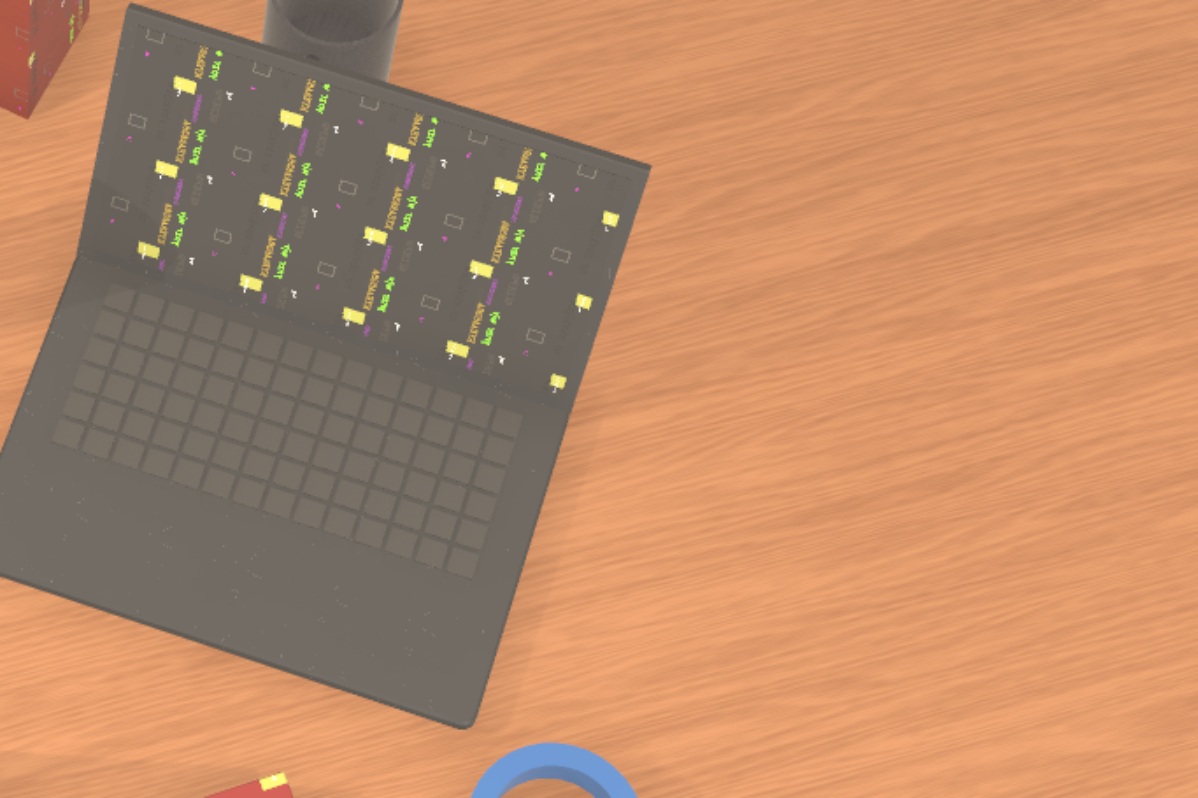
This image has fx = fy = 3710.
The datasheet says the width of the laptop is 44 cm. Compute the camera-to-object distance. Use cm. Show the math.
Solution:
True size = 44.0 cm (your figure)
Edges: (61, 293), (559, 448)
Size in pixels = sqrt((559 - 61)^2 + (448 - 293)^2) = 522 px
Distance = focal length * true size / size in pixels = 3710 * 44.0 / 522 = 312.7 cm
